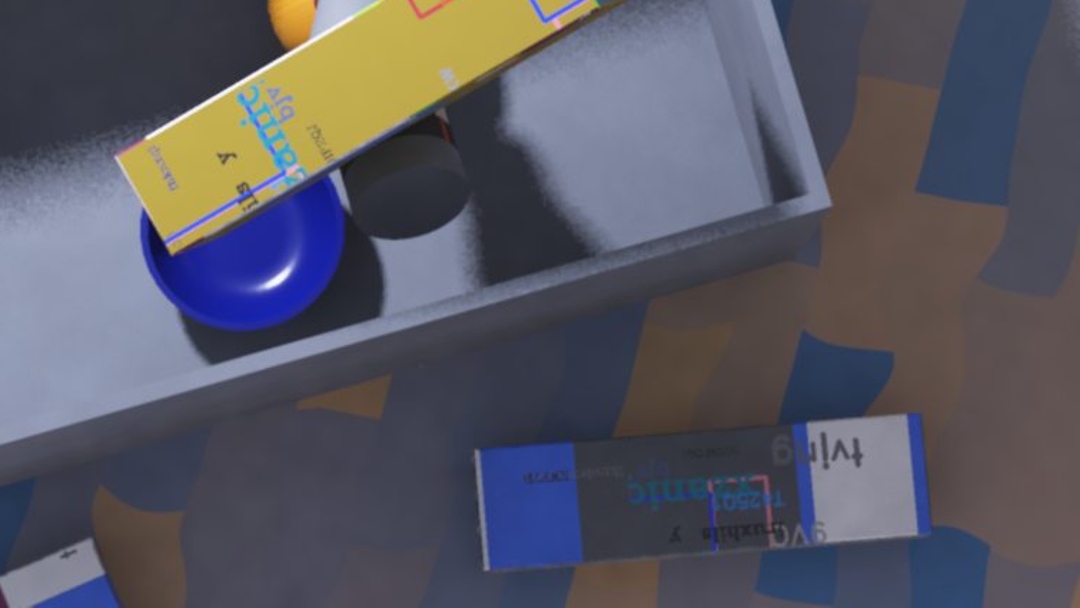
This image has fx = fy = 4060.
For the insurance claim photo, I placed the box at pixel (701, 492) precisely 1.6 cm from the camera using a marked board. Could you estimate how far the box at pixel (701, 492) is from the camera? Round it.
Roughly 1.6 m. The 1.6 cm figure must have the wrong number or unit.
